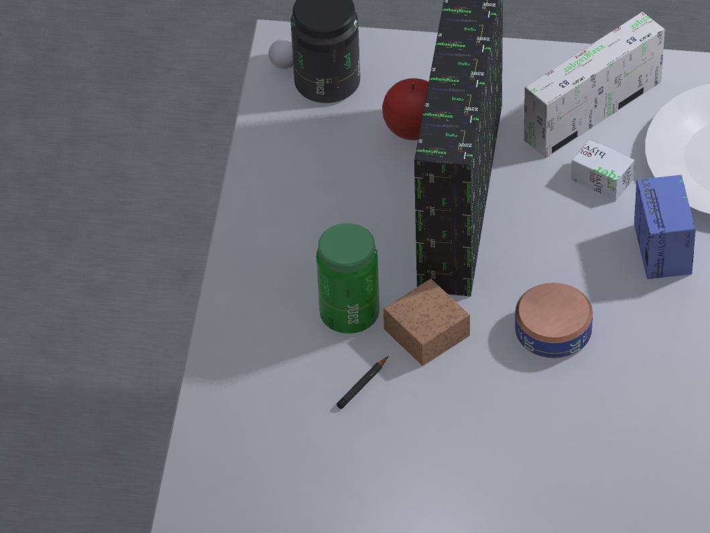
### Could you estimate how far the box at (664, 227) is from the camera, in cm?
352 centimeters

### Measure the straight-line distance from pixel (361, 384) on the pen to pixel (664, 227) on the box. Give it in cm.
38 centimeters

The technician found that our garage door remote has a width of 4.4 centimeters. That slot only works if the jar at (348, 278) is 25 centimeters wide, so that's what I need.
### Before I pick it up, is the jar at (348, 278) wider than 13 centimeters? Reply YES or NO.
NO

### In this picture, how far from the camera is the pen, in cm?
347 centimeters

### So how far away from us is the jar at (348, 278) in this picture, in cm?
345 centimeters

